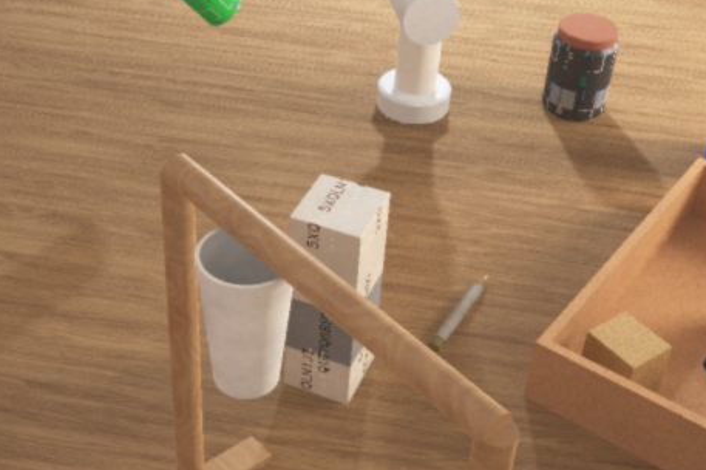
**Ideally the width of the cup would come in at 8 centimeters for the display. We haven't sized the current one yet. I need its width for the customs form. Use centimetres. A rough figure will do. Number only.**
6

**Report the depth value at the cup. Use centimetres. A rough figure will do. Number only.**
75

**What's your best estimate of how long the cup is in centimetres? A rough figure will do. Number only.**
11

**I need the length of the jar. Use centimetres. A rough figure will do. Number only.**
14

